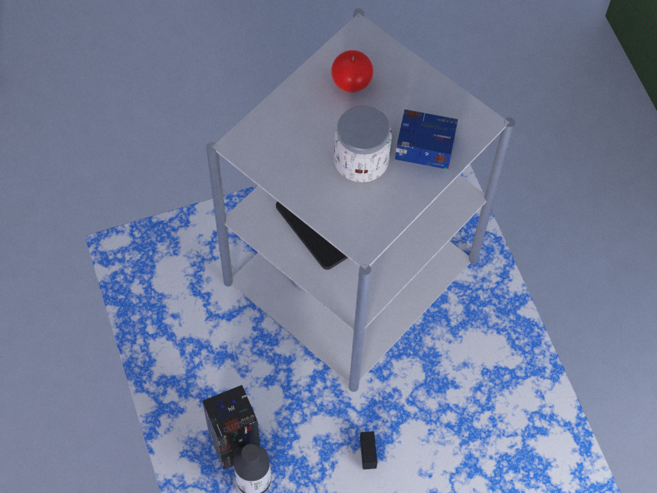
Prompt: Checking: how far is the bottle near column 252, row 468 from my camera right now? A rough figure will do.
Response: about 2.2 m

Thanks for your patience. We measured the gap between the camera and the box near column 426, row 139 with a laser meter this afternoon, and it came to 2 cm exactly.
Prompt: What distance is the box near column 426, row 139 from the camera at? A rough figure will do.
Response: About 2 m, going by the photo. Is 2 cm a typo?

